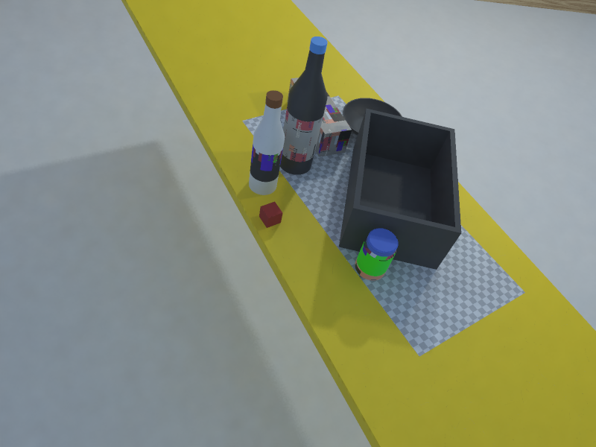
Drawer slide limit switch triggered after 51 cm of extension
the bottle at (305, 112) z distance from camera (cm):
92.2
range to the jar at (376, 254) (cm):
84.2
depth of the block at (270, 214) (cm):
92.8
